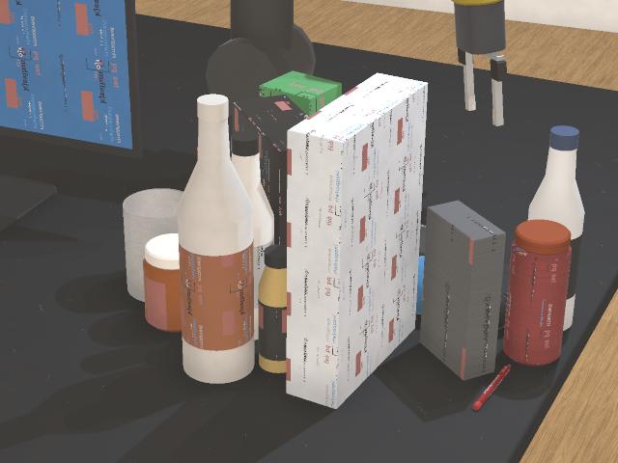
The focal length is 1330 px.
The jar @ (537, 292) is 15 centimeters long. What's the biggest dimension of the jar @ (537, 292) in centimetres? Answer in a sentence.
The overall length of the jar @ (537, 292) works out to 15 centimetres.
